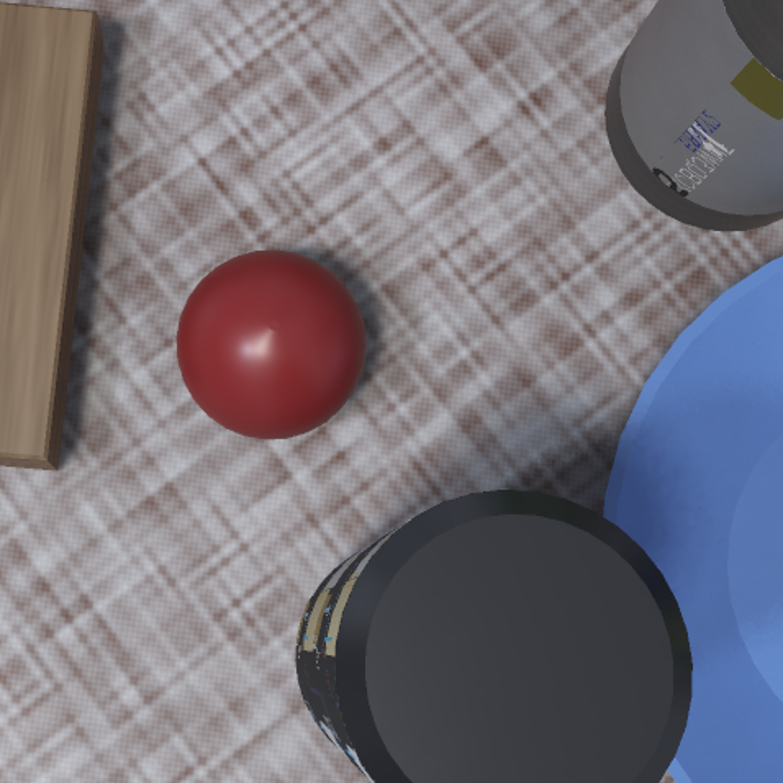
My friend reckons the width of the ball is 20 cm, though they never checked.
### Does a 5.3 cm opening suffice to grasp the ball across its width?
Yes

